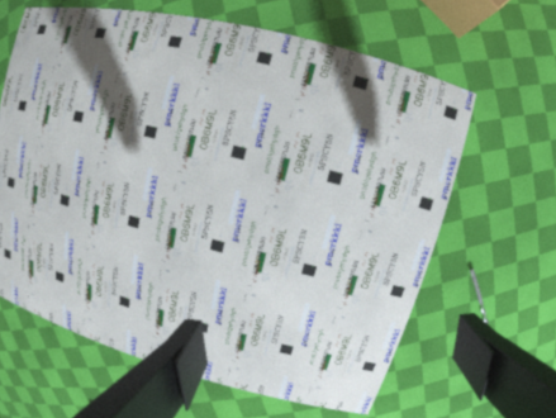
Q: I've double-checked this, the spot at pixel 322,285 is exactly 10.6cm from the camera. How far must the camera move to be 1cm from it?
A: 9.6cm
